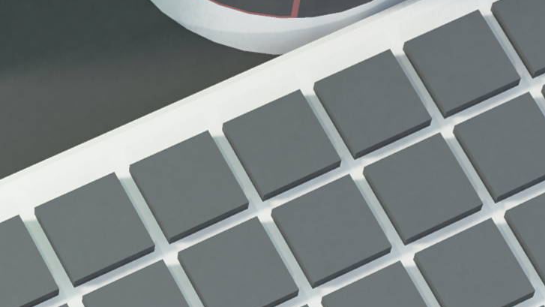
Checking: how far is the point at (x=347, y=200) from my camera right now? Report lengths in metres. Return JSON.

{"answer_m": 0.577}

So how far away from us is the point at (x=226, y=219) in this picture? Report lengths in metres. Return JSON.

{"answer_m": 0.577}

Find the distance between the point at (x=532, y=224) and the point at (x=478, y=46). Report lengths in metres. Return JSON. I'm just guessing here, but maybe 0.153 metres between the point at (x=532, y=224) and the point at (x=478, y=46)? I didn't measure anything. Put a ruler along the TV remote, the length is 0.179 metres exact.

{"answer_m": 0.037}

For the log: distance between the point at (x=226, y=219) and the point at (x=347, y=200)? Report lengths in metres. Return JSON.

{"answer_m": 0.022}

